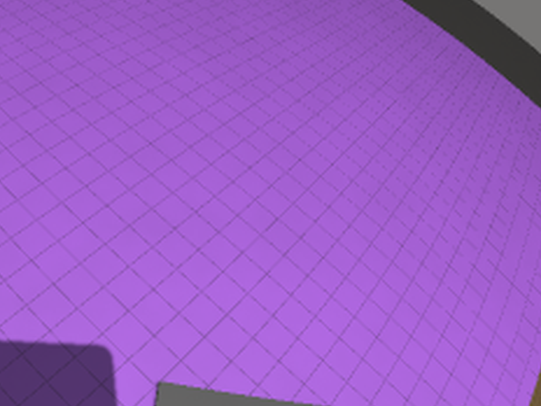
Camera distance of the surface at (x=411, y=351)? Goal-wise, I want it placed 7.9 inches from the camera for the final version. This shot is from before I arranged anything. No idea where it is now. Roughly 11.7 inches.
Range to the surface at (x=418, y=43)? Estimated at 22.5 inches.
